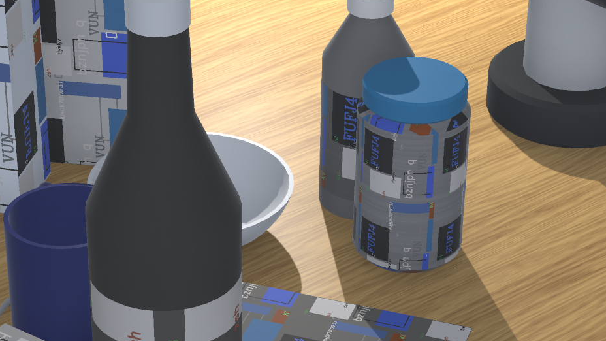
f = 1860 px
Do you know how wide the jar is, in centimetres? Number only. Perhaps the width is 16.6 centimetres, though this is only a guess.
6.9
